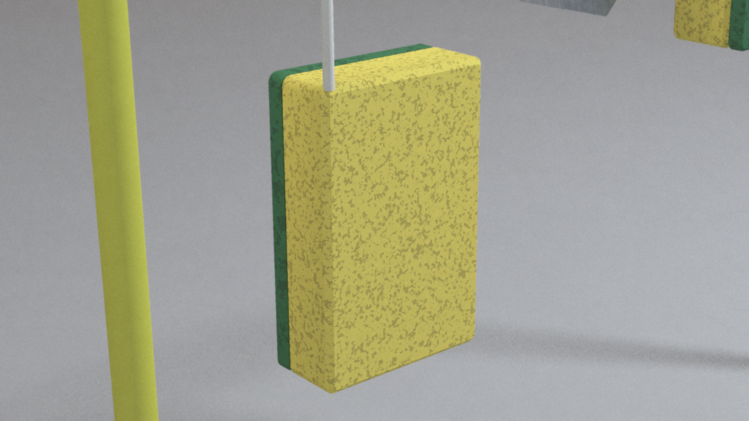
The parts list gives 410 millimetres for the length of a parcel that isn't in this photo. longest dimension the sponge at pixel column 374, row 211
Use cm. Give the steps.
Distance from the camera ≈ 41.3 cm
Edges: (373, 52), (384, 373)
Size in pixels = √((384 − 373)² + (373 − 52)²) = 321 px
Focal length ≈ 1320 px
Physical size = distance from the camera × size in pixels ÷ focal length = 41.3 × 321 ÷ 1320 = 10.0 cm
